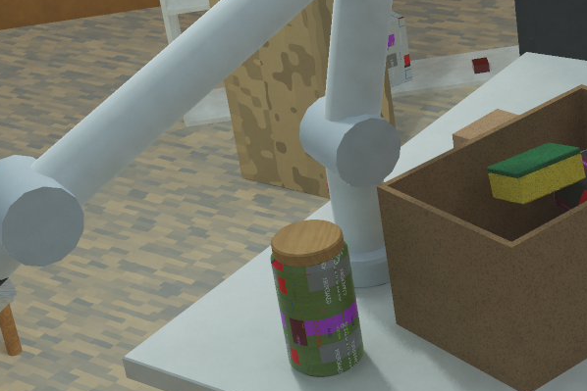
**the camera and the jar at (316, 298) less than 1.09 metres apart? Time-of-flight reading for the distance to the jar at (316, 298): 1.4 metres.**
No

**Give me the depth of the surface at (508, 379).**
About 1.39 metres

